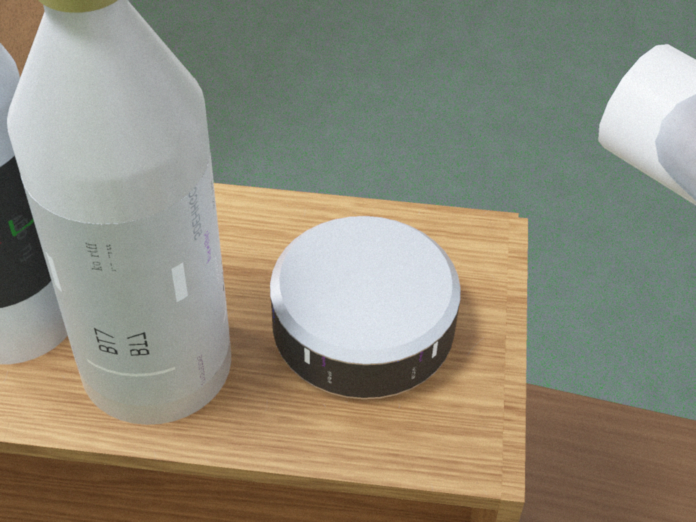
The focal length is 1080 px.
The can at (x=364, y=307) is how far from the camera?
It's 46.9 cm away.

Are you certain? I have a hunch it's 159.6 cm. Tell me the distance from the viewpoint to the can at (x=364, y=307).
Its depth is about 46.9 cm.

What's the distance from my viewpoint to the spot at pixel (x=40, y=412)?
47.2 cm or so.

